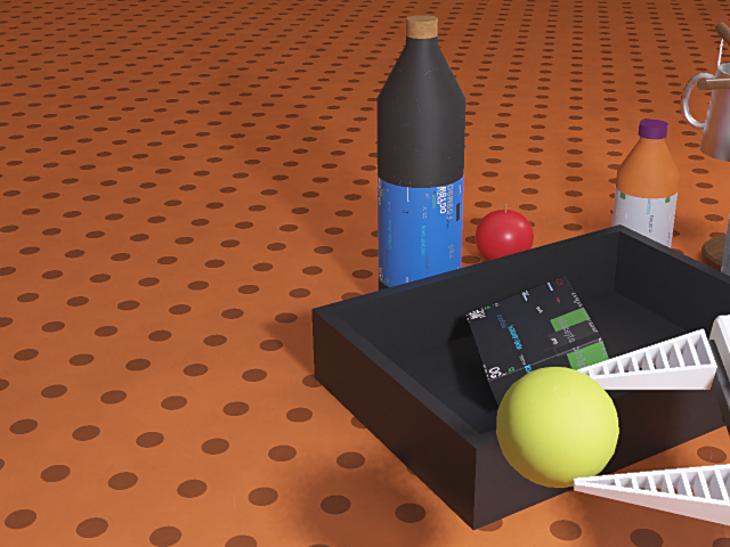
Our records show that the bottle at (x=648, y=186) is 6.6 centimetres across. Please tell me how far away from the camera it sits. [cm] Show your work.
True span = 6.6 cm (as stated)
Edges: (616, 177), (677, 185)
Apparent span = √((677 − 616)² + (185 − 177)²) = 62 px
Focal length ≈ 1030 px
Distance from the camera = focal length × true span / apparent span = 1030 × 6.6 / 62 = 109.6 cm
